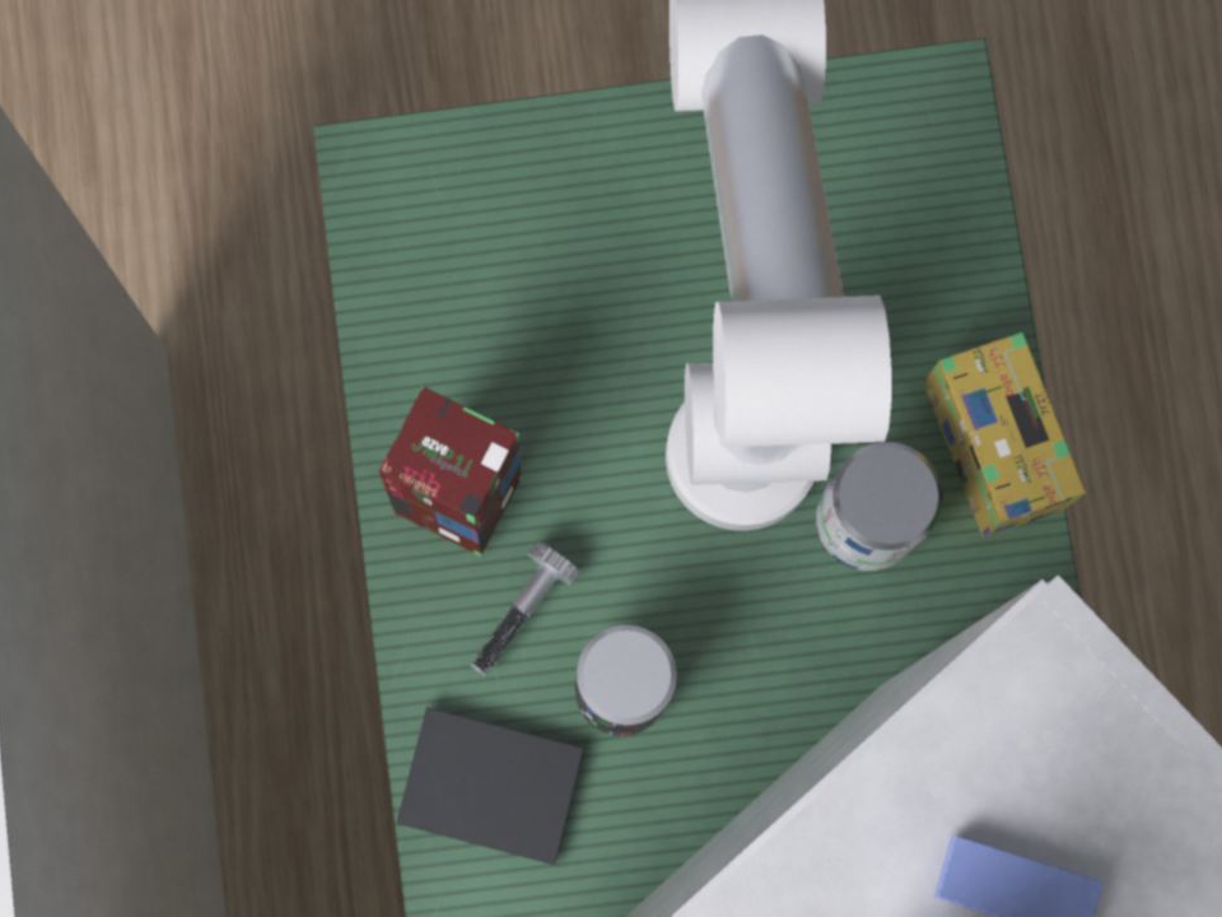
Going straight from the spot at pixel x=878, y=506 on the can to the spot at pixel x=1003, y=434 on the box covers 11.2 cm.
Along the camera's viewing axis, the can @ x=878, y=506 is 165.4 cm out.
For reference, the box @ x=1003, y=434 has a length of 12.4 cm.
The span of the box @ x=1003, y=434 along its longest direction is 12.4 cm.
